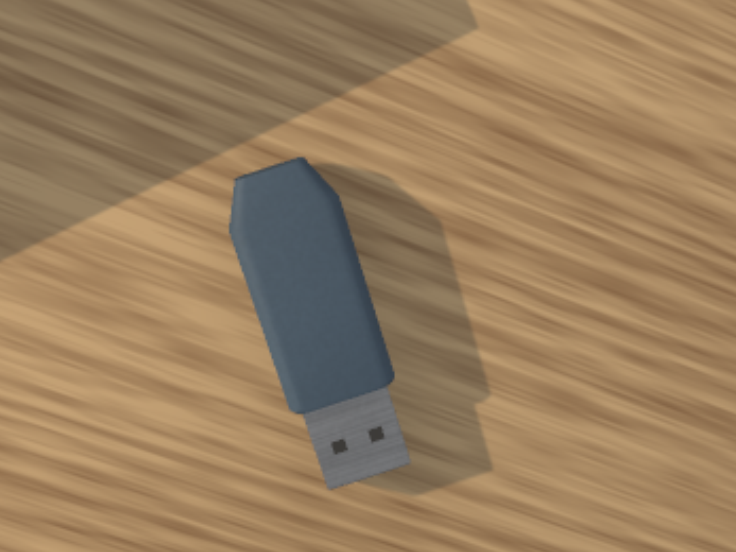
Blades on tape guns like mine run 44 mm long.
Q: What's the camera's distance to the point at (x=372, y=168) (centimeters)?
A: 14.4 cm
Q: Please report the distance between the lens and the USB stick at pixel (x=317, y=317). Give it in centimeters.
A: 14 cm
